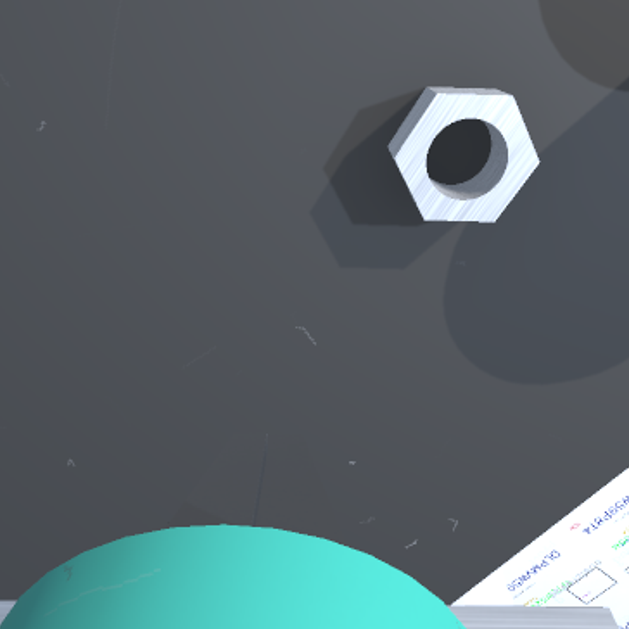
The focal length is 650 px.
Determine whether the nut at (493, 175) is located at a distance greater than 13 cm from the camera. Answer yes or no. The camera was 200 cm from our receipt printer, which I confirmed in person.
yes
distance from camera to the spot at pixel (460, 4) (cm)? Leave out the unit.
19.7
